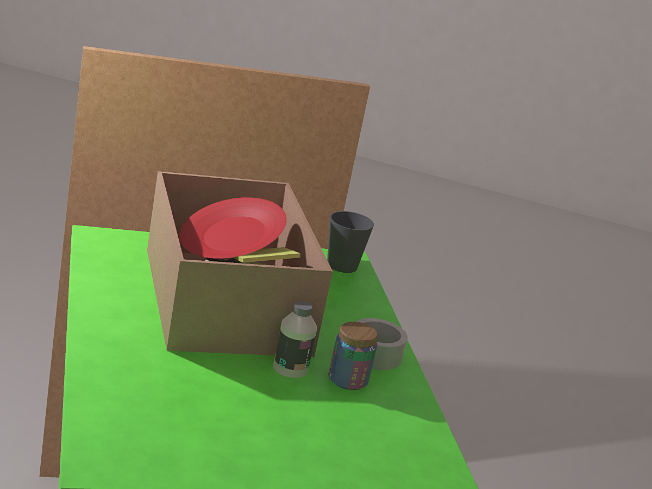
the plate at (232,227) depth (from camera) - 2.08 metres.
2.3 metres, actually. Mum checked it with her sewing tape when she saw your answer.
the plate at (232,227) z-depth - 2.3 metres.
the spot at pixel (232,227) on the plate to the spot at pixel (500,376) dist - 2.11 metres.
